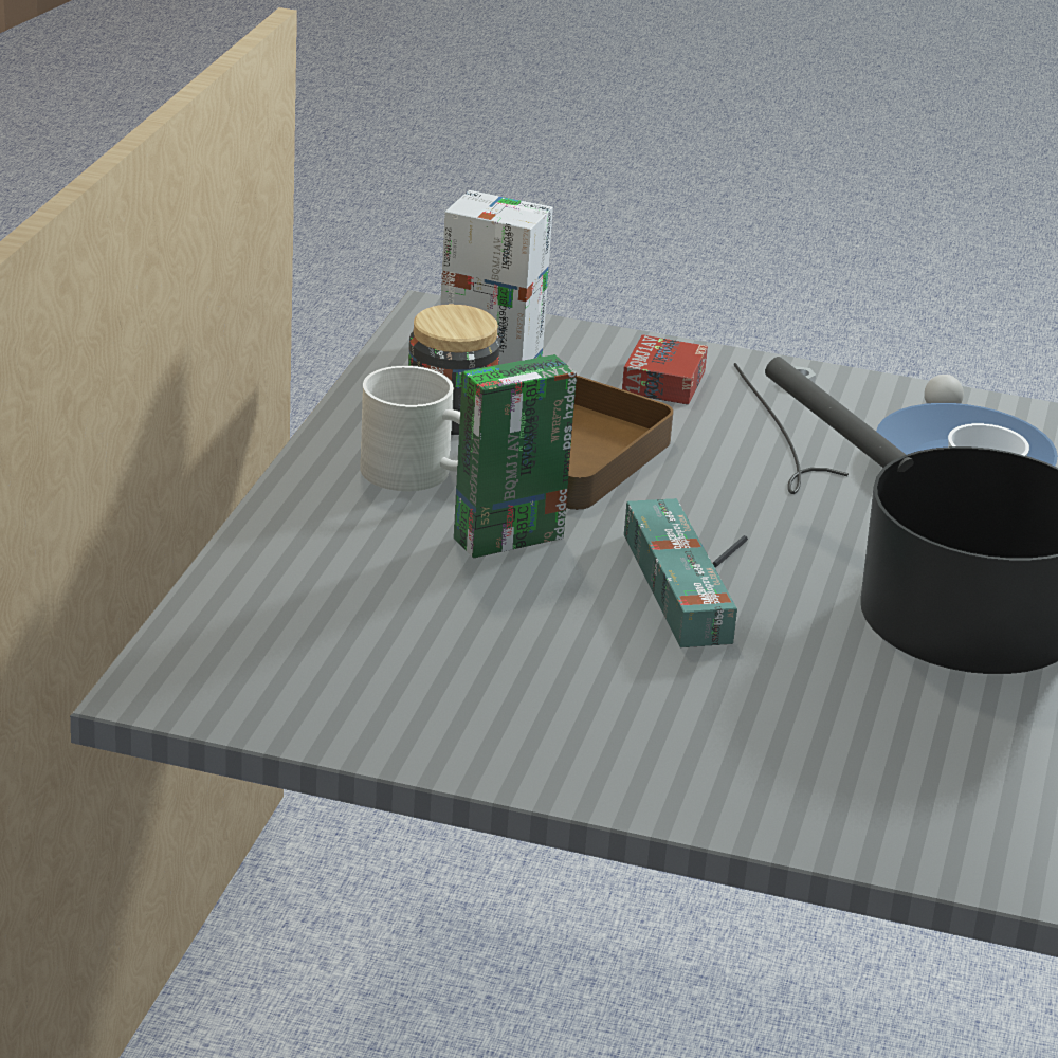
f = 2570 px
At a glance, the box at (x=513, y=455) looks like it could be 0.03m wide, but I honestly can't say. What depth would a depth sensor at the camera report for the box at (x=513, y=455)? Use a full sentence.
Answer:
The depth of the box at (x=513, y=455) is 2.27m.
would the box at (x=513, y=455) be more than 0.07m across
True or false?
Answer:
True.
